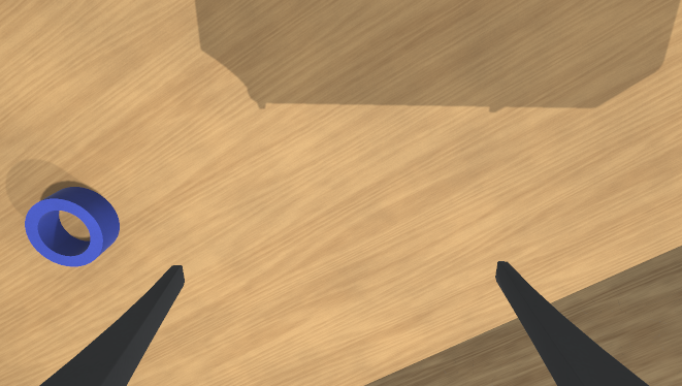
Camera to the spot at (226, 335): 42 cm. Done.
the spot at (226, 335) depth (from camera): 42 cm
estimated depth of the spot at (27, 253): 39 cm
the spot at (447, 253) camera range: 37 cm
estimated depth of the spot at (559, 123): 32 cm
